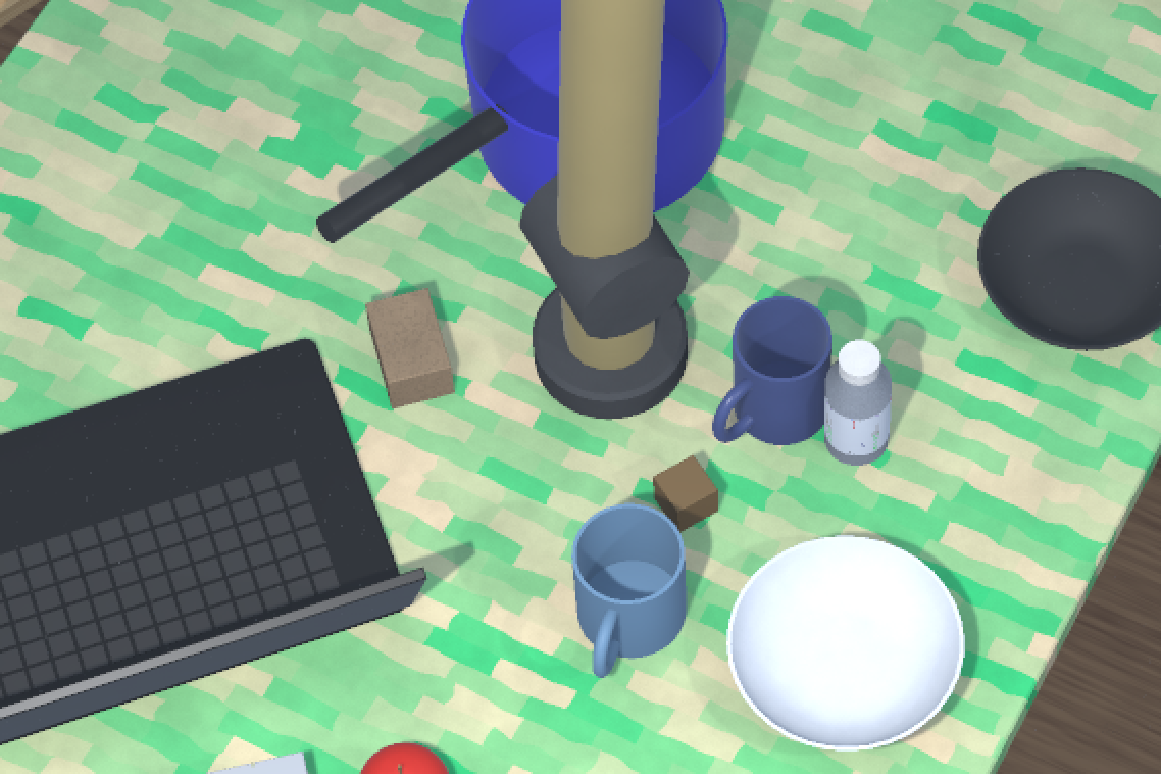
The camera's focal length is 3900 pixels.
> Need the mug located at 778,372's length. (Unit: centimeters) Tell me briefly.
The overall length of the mug located at 778,372 works out to 11 centimeters.
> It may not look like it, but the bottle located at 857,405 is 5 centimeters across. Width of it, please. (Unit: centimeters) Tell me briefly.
The width across the bottle located at 857,405 works out to 5 centimeters.
